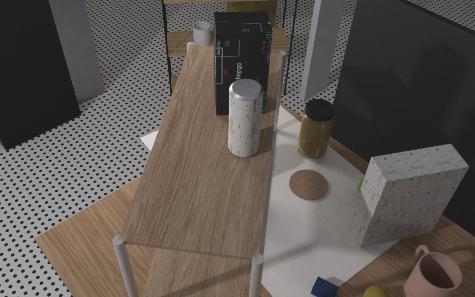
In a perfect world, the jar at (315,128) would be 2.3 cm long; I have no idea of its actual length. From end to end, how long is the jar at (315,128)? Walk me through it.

Depth ~ 108.2 cm
Edges: (310, 158), (321, 99)
Apparent size = sqrt((321 - 310)**2 + (158 - 99)**2) = 60 px
Focal length ~ 460 px
True size = depth * apparent size / focal length = 108.2 * 60 / 460 = 14.1 cm
